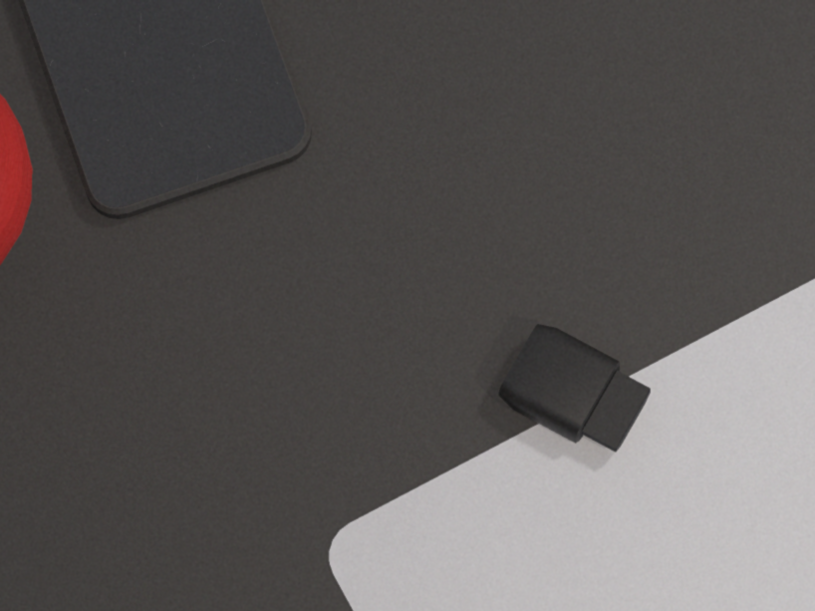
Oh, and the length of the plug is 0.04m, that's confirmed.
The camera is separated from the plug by 1.52m.
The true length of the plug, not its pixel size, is 0.04m.
